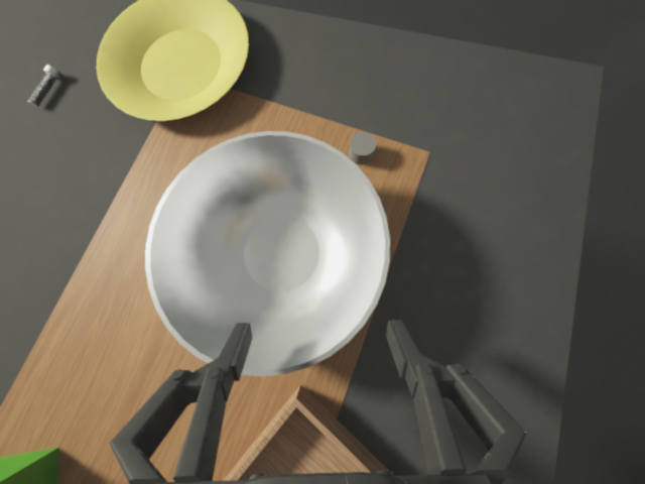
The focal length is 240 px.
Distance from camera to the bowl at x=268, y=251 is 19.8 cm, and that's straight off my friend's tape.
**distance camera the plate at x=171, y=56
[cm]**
That's 23.7 cm.

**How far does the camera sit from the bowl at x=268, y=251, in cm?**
The depth is 19.8 cm.

